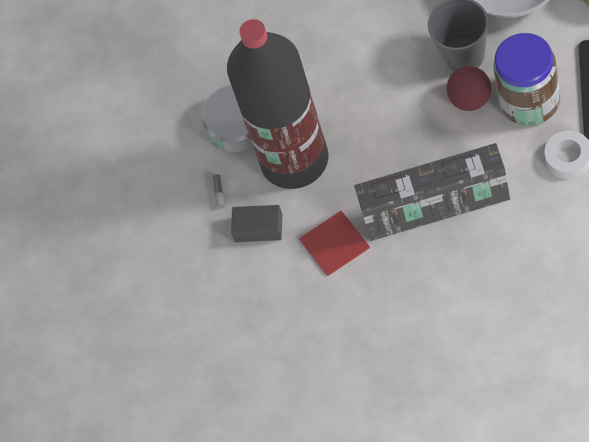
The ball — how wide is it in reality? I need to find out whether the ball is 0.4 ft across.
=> About 0.2 ft across.
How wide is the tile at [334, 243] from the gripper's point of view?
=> Probably around 0.2 ft.
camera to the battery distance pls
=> 10.4 ft from the camera.
